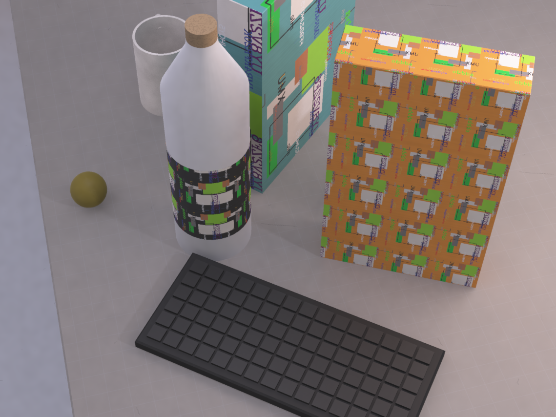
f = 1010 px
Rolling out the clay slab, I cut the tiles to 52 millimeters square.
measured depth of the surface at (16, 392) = 2019 millimeters
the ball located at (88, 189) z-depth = 1168 millimeters
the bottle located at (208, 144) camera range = 1001 millimeters
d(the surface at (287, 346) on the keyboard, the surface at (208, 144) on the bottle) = 231 millimeters
